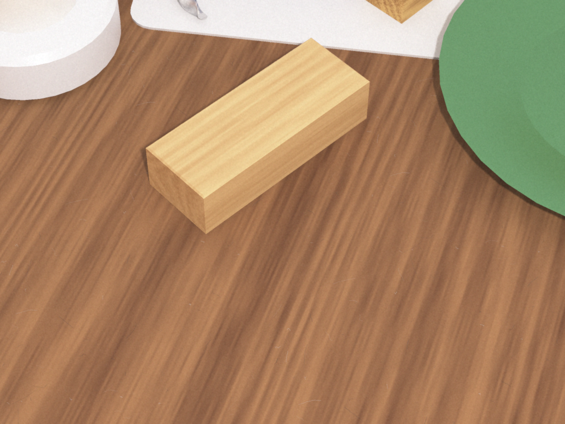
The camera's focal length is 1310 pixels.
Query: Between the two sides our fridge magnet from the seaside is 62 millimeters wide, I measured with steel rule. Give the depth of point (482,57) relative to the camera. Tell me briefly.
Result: The depth at point (482,57) is 755 millimeters.
